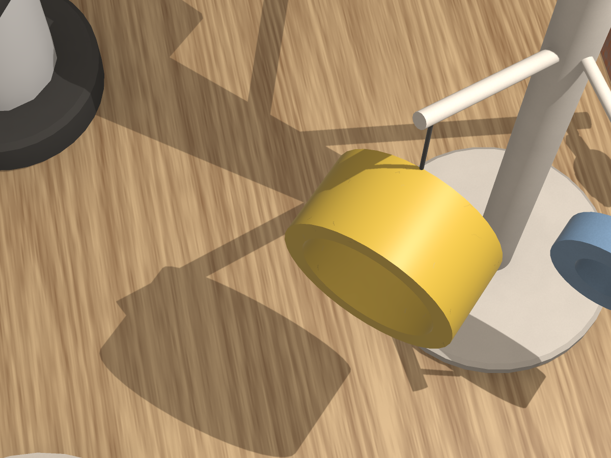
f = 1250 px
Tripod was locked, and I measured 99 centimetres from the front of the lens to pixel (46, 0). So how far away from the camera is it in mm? 990 mm
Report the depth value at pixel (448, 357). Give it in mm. 902 mm
